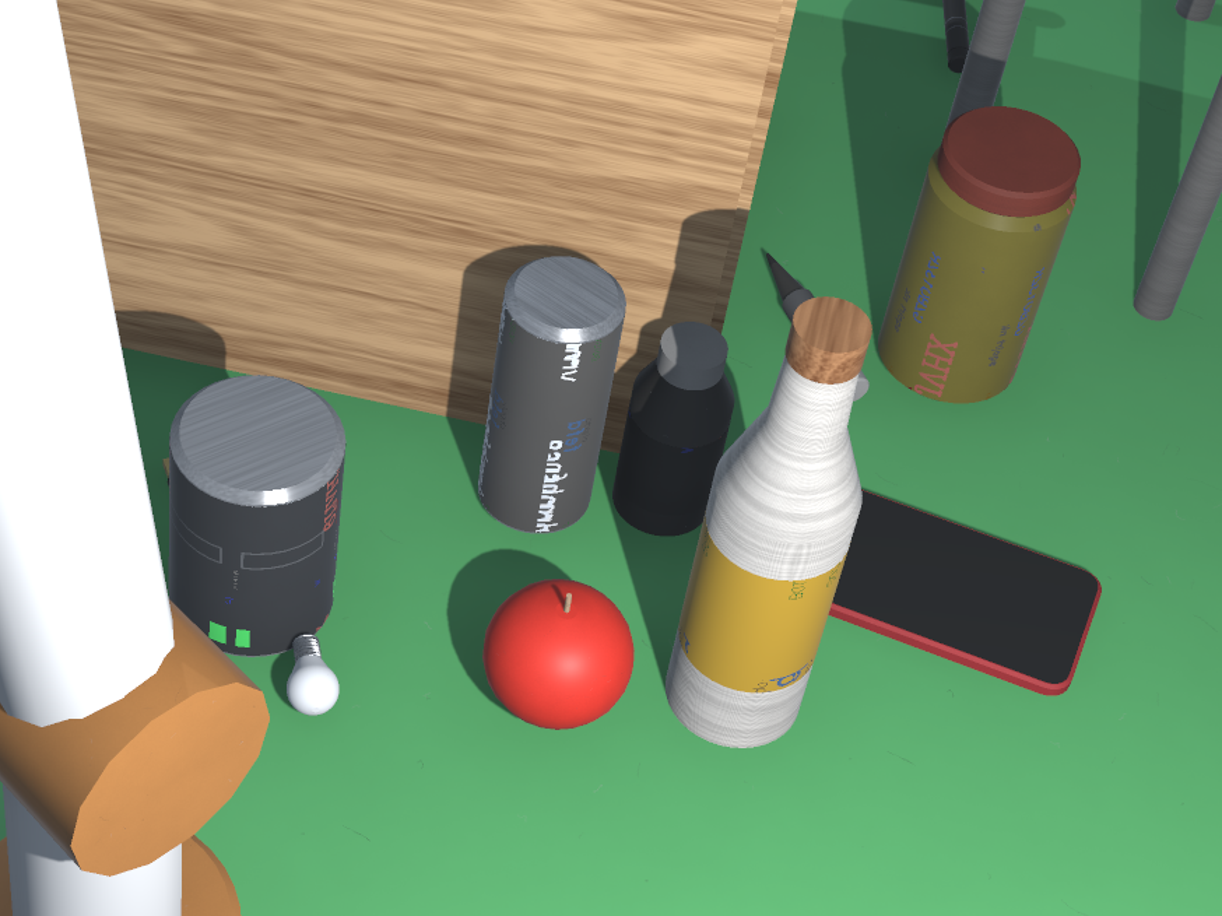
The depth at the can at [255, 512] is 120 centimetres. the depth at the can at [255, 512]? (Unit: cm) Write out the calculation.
Distance from the camera = 120.0 cm (as stated)
There's nothing to calculate: the depth is 120.0 cm.
